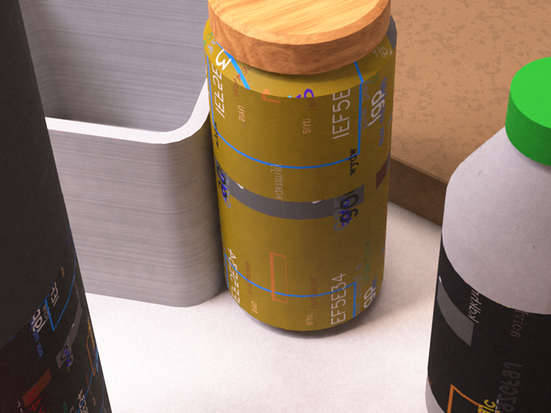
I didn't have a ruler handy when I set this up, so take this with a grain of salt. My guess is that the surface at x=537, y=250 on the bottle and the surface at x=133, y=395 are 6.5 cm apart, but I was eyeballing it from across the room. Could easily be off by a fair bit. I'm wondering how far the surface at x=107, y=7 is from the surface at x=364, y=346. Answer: 16.4 cm
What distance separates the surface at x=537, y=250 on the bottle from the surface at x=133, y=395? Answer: 16.6 cm
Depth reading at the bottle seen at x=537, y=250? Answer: 33 cm
